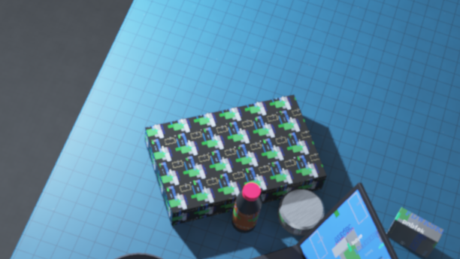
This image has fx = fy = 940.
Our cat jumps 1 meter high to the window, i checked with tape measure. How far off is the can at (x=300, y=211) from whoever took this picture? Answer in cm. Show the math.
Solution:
Actual size ≈ 8.8 cm
Edges: (282, 227), (315, 194)
Size in pixels = √((315 − 282)² + (227 − 194)²) = 47 px
Depth = focal length × actual size / size in pixels = 940 × 8.8 / 47 = 176.0 cm
